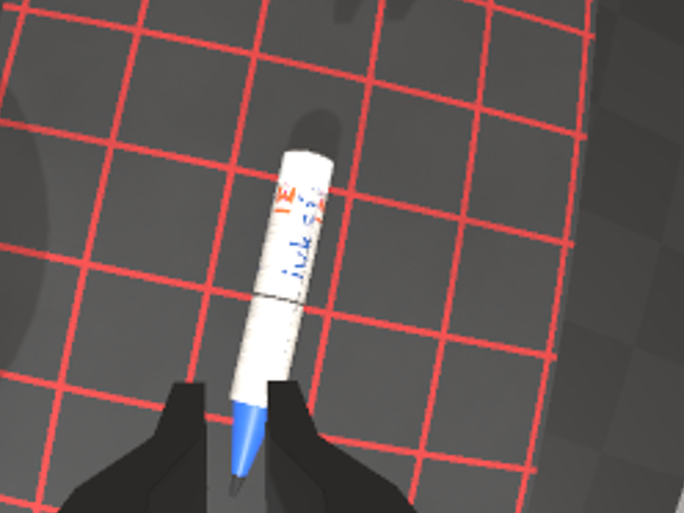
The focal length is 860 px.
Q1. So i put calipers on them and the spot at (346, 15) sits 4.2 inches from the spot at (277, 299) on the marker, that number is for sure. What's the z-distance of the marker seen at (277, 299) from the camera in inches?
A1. The marker seen at (277, 299) is at a depth of 10.5 inches.

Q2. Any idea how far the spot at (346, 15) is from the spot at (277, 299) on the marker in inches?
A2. The vector from the spot at (277, 299) on the marker to the spot at (346, 15) has a length of 4.2 inches.

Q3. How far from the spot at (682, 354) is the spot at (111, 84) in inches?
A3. The spot at (111, 84) and the spot at (682, 354) are 9.3 inches apart.

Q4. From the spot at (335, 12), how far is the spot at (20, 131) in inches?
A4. As the crow flies, the spot at (335, 12) to the spot at (20, 131) is 4.6 inches.

